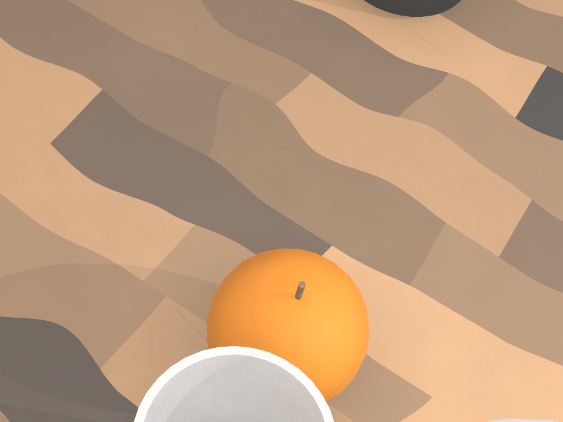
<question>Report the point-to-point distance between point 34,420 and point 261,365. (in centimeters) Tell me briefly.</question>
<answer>Roughly 10.9 centimeters in a straight line.</answer>
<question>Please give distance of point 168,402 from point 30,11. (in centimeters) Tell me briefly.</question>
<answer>Roughly 24.5 centimeters in a straight line.</answer>
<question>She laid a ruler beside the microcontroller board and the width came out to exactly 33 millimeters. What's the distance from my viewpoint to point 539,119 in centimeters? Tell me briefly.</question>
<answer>Estimated at 47.9 centimeters.</answer>
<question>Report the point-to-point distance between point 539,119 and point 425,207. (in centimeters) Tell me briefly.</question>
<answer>Approximately 8.7 centimeters.</answer>
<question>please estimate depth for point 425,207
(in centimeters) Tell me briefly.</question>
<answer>Approximately 44.2 centimeters.</answer>
